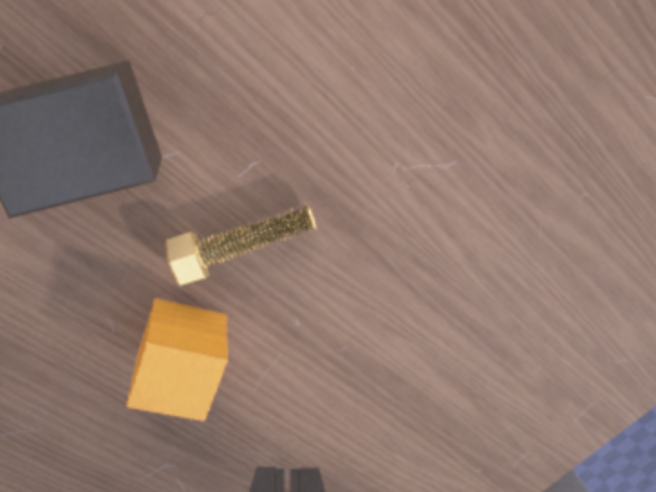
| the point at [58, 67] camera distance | 15.1 centimetres. |
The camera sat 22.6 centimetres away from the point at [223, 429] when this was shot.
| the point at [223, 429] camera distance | 22.6 centimetres. |
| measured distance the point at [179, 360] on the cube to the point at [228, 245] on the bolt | 4.1 centimetres. |
